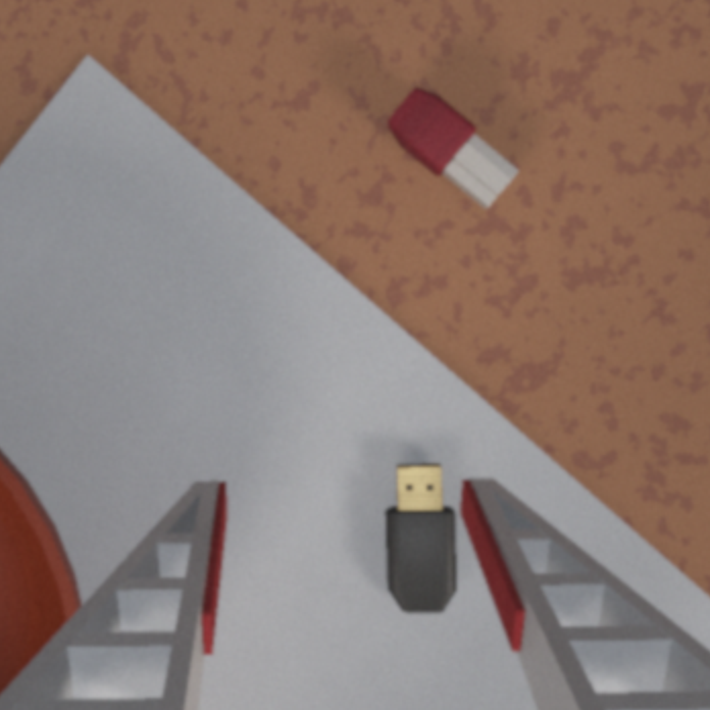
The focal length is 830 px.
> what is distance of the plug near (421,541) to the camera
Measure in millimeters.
223 mm
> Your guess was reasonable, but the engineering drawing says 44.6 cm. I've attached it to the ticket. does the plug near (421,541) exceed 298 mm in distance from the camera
yep
